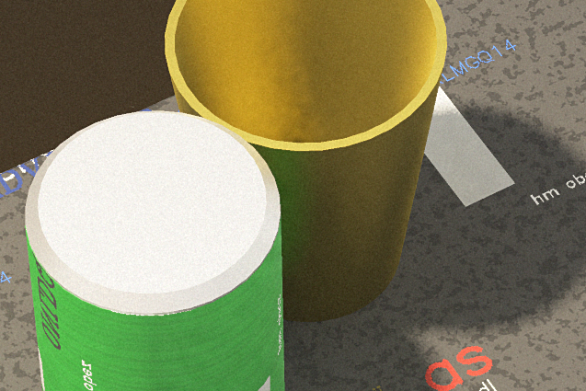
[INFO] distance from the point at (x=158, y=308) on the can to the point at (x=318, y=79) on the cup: 15 centimetres
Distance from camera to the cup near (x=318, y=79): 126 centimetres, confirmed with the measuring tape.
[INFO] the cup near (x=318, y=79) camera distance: 126 centimetres
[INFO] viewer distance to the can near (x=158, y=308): 113 centimetres
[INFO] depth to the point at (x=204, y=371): 116 centimetres
